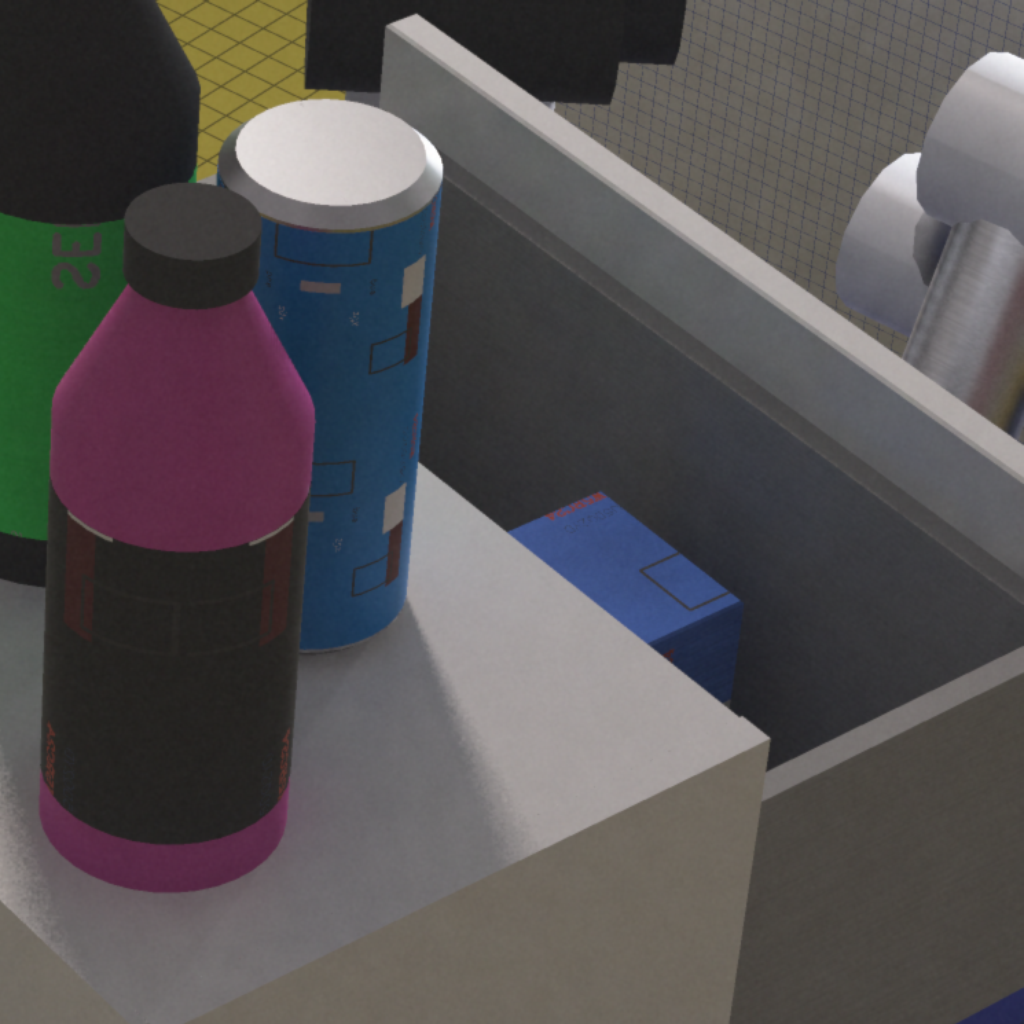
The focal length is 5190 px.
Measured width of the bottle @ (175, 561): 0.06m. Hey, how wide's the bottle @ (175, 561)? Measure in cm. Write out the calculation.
Real size = 6.0 cm (as stated)
So the width is 6.0 cm.
